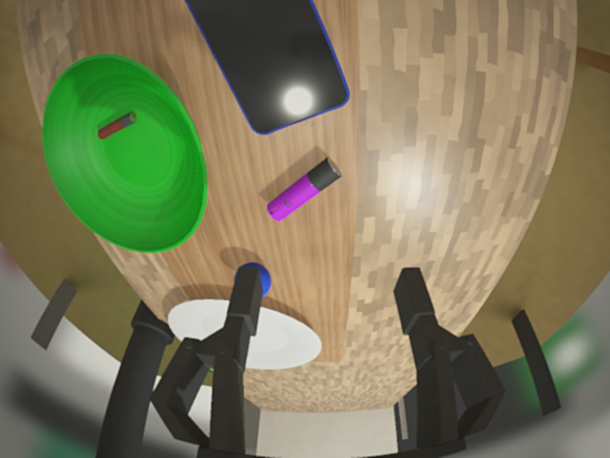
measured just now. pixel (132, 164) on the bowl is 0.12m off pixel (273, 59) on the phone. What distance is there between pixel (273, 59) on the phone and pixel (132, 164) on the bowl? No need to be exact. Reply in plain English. It comes to 0.12m.
